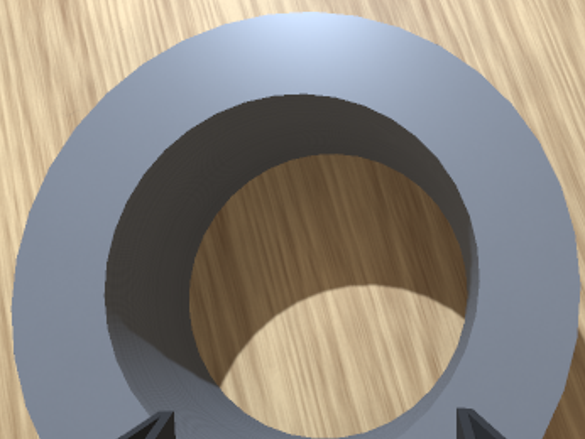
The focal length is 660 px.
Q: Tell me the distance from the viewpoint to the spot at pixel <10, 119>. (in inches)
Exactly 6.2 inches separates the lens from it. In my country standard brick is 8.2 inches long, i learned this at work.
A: 6.2 inches
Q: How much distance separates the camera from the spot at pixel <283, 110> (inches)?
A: 4.5 inches
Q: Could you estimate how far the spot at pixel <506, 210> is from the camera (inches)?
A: 3.8 inches
